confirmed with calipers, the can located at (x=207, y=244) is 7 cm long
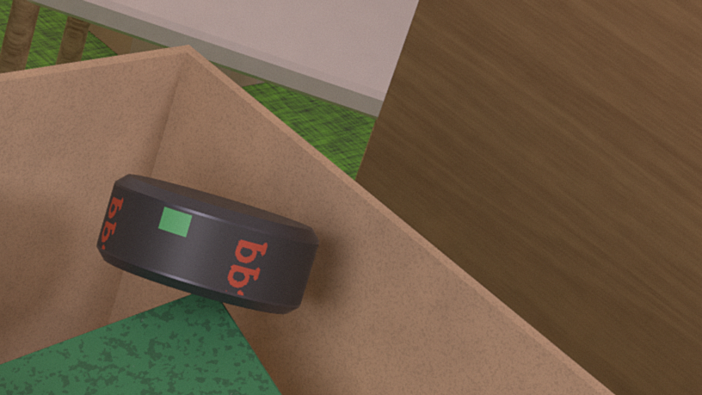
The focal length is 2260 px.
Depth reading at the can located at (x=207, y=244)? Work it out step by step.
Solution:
Physical span = 7.0 cm, as given
Edges: (105, 215), (309, 275)
Span in the image = sqrt((309 - 105)^2 + (275 - 215)^2) = 213 px
Depth = focal length * physical span / span in the image = 2260 * 7.0 / 213 = 74.3 cm
